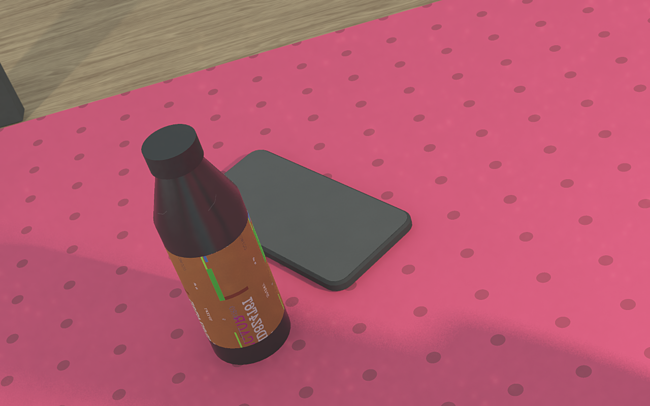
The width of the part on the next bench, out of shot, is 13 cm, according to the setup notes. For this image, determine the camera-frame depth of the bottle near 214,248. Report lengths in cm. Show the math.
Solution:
Real span ≈ 4.8 cm
Opposite edges: (172, 262), (252, 225)
Span in the image = √((252 − 172)² + (262 − 225)²) = 88 px
Focal length ≈ 1090 px
Depth = focal length × real span / span in the image = 1090 × 4.8 / 88 = 59.5 cm
